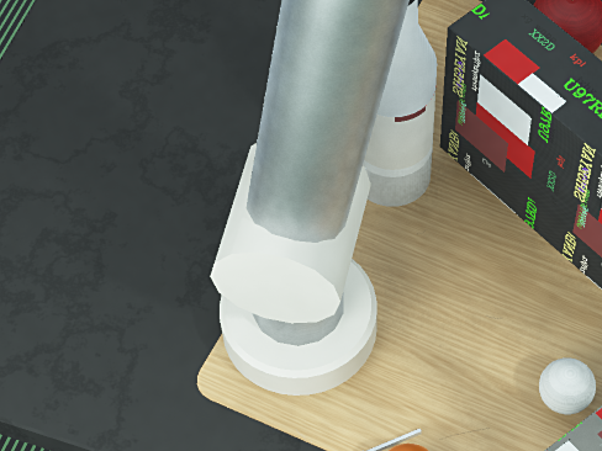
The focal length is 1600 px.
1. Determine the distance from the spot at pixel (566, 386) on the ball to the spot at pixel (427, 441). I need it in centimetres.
around 10.6 cm
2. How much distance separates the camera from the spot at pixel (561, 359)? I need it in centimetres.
around 111.2 cm
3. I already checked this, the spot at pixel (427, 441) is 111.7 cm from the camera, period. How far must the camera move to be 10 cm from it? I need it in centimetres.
101.7 cm
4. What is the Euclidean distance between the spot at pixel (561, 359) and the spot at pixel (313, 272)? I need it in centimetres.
around 21.5 cm
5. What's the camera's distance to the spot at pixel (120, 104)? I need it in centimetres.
around 128.6 cm
